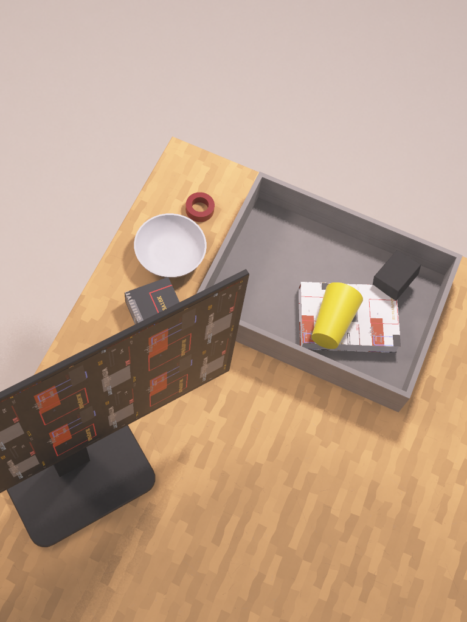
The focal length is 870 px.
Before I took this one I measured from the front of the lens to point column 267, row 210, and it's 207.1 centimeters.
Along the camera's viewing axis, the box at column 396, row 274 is 193.5 centimeters out.
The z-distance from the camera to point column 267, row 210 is 207.1 centimeters.
